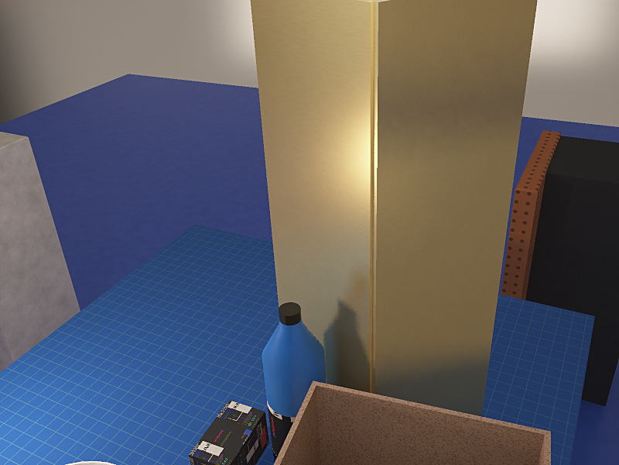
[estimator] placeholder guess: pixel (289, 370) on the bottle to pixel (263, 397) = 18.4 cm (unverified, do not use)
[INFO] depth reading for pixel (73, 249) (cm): 335.7
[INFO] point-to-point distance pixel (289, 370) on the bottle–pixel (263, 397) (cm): 31.2
